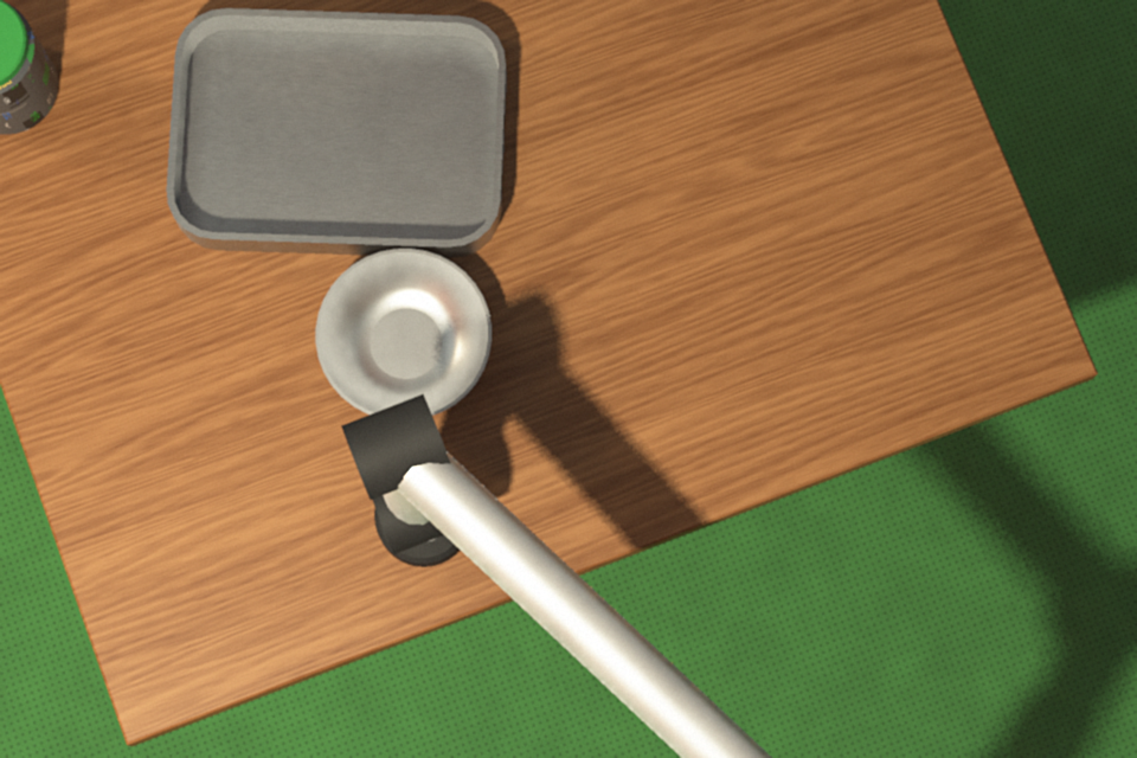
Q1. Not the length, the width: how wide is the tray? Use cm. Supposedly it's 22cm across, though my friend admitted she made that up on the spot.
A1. 29cm.

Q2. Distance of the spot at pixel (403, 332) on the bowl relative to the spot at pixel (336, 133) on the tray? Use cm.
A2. 19cm.

